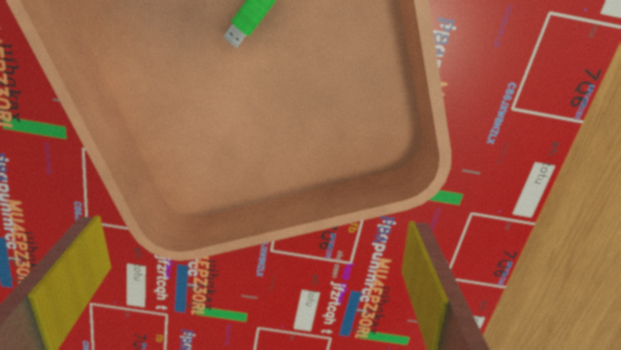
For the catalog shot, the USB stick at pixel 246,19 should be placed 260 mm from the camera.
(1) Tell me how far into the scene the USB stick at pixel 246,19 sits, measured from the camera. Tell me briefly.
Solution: Looks like 294 mm.
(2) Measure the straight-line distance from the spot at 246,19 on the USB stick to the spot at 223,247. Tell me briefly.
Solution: Estimated: 166 mm.
